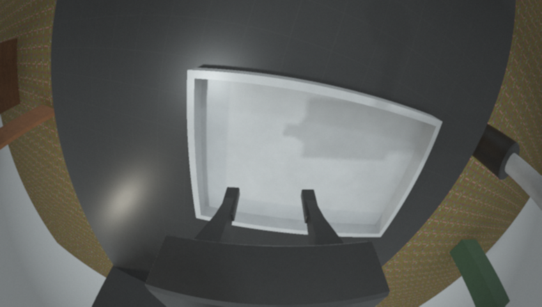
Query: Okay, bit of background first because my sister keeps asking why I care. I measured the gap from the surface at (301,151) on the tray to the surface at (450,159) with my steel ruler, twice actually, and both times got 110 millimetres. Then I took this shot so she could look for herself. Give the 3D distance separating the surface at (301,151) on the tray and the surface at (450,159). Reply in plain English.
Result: Straight-line distance, the surface at (301,151) on the tray to the surface at (450,159): 110 millimetres.
